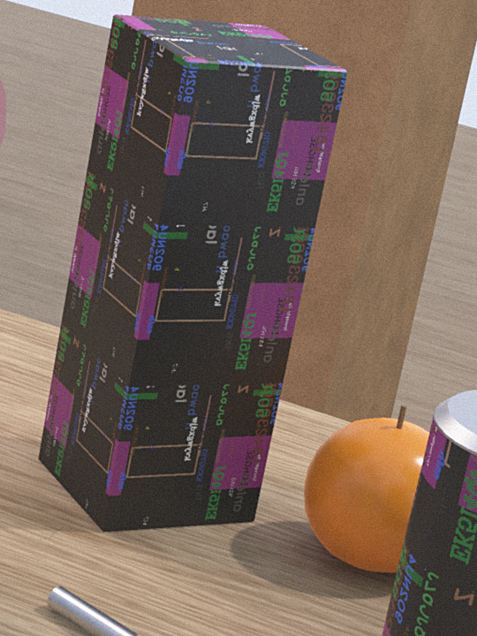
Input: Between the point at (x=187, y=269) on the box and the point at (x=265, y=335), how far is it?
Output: 51 mm
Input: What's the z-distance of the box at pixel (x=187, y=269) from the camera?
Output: 813 mm
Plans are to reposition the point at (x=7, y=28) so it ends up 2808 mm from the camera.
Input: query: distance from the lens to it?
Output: 5545 mm
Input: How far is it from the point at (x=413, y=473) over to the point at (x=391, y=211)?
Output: 1556 mm
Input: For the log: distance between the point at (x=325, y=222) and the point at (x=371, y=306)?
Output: 169 mm
